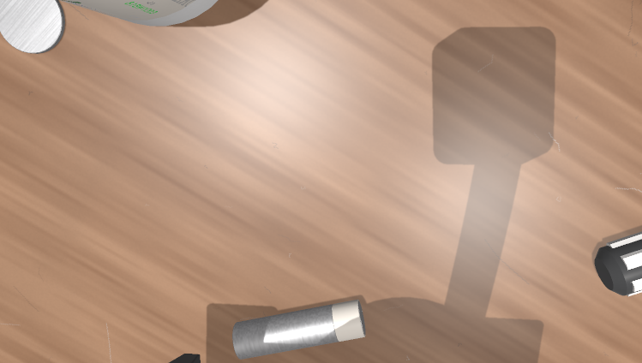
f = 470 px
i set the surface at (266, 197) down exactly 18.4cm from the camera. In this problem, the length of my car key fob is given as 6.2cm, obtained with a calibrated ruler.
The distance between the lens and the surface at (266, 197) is 18.4cm.
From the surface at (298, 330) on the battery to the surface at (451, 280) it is 6.2cm.
